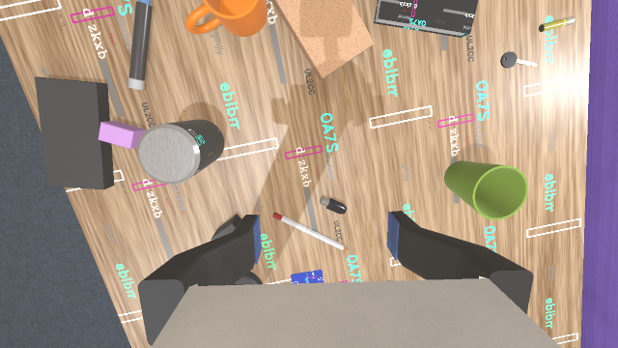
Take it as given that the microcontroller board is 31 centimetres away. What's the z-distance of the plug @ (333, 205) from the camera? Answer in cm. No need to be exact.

44 centimetres

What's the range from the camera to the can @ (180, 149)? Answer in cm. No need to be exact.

30 centimetres

